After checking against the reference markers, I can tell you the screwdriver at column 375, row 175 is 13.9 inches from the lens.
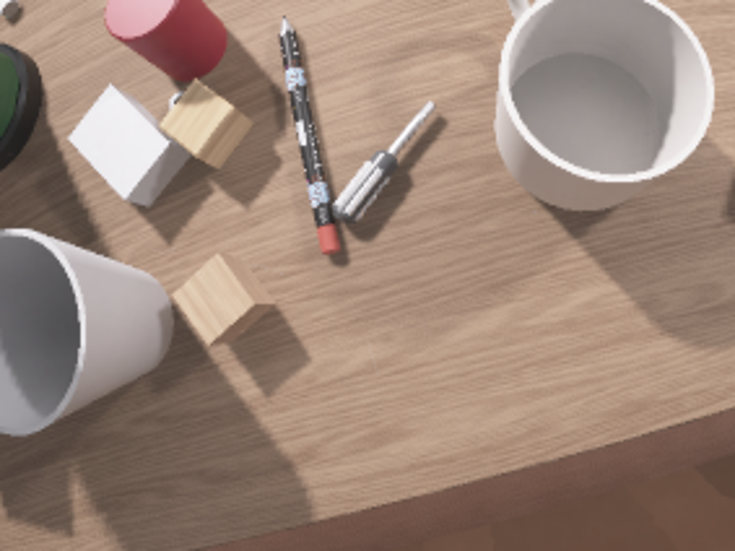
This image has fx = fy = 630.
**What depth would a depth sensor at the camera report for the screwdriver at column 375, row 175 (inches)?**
13.9 inches

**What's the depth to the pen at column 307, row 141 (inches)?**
14.5 inches

